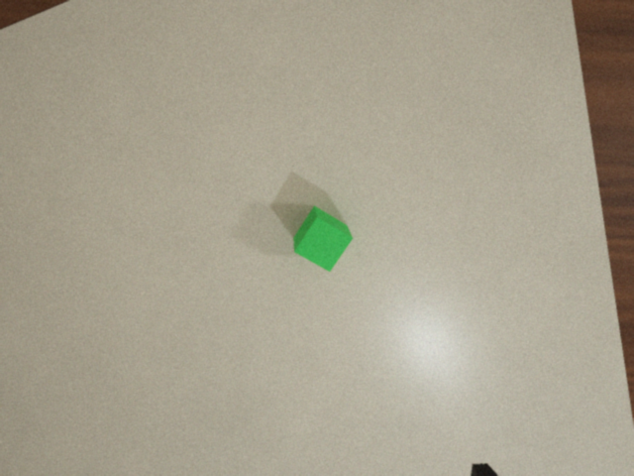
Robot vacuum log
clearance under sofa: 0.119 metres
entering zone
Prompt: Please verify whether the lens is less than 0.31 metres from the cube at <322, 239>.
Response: Yes.

